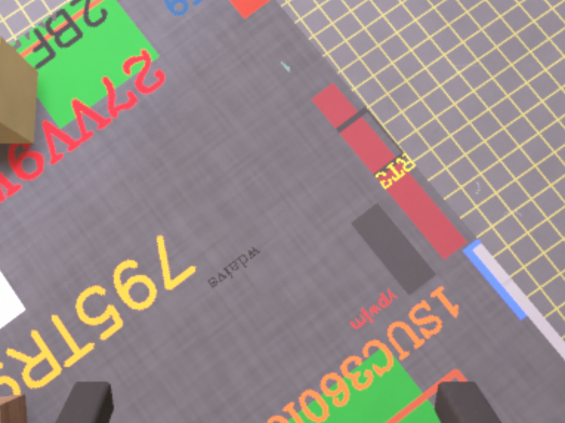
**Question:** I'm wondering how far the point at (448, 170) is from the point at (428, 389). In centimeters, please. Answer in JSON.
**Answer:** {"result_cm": 11.5}

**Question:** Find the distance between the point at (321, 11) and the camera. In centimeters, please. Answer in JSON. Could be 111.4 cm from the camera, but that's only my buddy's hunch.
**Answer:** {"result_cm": 28.7}

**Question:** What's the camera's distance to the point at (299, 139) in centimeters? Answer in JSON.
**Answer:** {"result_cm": 27.3}

